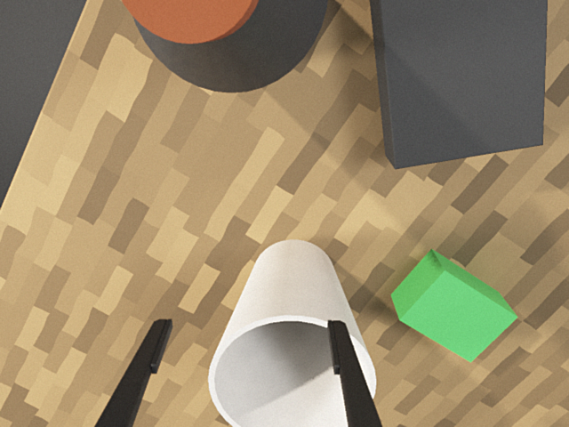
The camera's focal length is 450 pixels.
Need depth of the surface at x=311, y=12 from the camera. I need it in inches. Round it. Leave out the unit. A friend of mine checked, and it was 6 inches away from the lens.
6

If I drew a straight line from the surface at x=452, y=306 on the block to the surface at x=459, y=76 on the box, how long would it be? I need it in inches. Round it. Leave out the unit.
7

